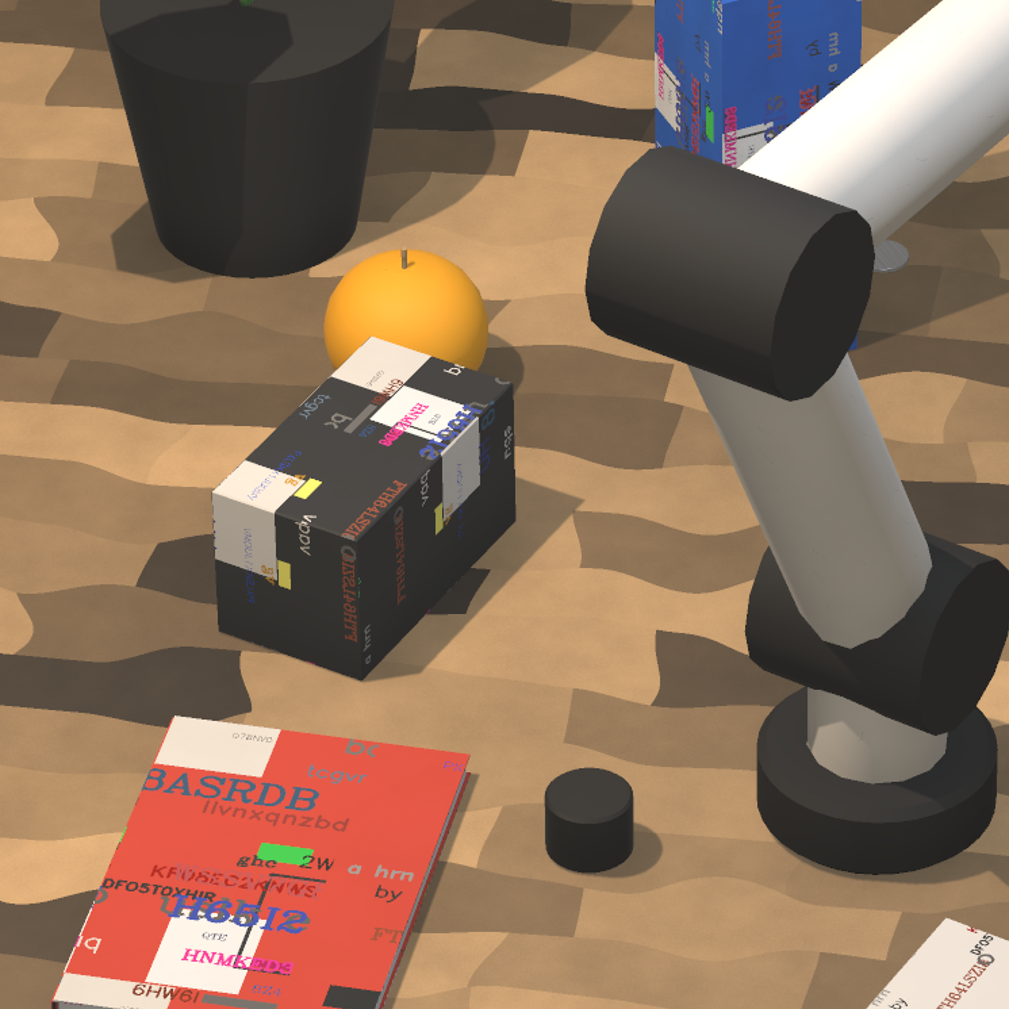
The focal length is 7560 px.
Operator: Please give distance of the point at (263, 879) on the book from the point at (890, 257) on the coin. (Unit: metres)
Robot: 0.53 metres
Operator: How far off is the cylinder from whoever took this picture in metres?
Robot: 3.12 metres
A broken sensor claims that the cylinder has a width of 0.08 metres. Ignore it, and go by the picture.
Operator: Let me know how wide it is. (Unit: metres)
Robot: 0.04 metres
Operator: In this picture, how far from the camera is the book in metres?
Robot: 3.11 metres
